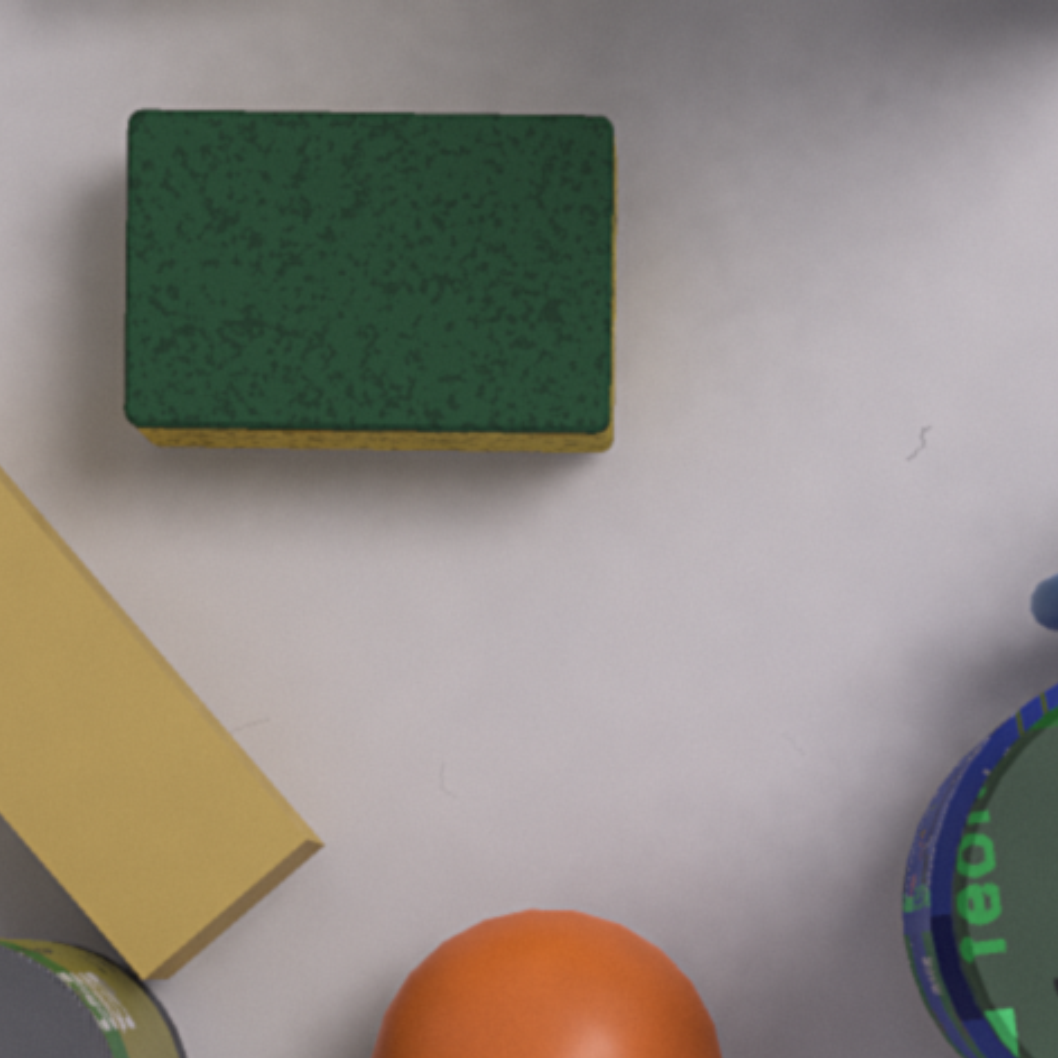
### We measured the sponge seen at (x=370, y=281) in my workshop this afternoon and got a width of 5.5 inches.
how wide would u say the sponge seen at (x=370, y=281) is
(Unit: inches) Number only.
5.5

